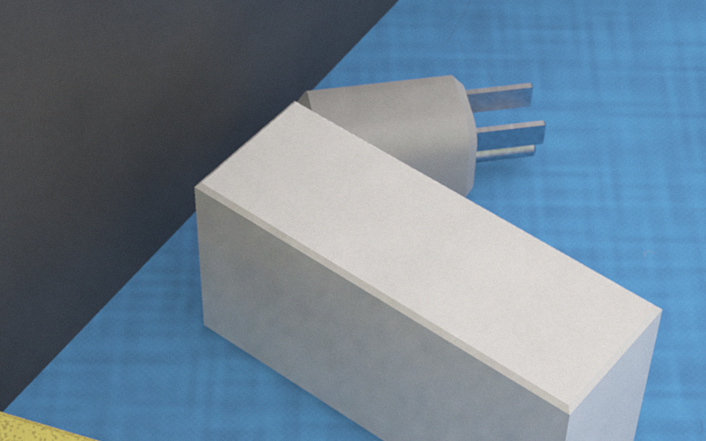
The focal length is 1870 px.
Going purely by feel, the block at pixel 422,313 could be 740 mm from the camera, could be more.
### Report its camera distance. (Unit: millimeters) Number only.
361

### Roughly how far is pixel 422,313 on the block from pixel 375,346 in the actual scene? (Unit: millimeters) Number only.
19

